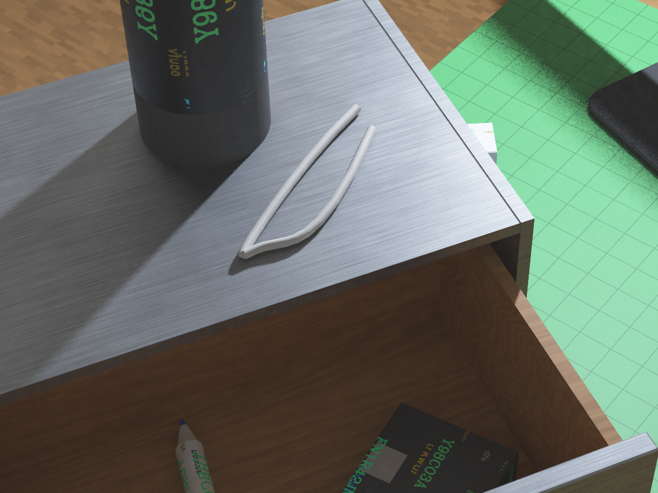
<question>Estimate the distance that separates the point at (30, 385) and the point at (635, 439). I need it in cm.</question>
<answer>29.7 centimetres</answer>
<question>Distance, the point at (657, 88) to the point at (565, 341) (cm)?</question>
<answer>33.3 centimetres</answer>
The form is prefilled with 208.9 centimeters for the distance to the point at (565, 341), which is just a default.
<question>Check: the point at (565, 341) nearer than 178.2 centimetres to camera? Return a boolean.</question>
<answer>True</answer>
